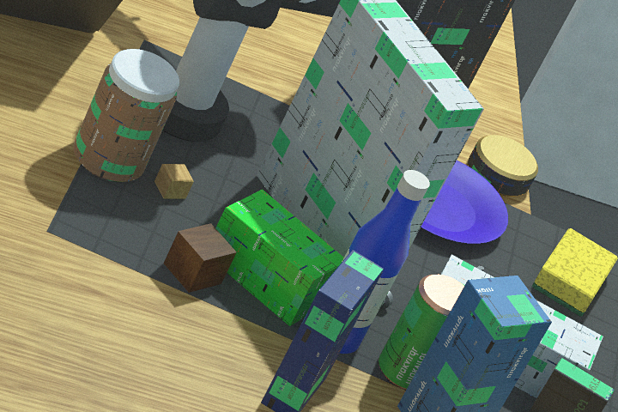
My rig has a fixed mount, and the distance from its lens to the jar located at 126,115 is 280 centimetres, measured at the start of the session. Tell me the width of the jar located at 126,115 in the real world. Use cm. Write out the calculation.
Depth ≈ 280.0 cm (as stated)
Endpoints: (92, 101), (162, 130)
Size in the image = √((162 − 92)² + (130 − 101)²) = 76 px
Focal length ≈ 2490 px
Real size = depth × size in the image / focal length = 280.0 × 76 / 2490 = 8.5 cm
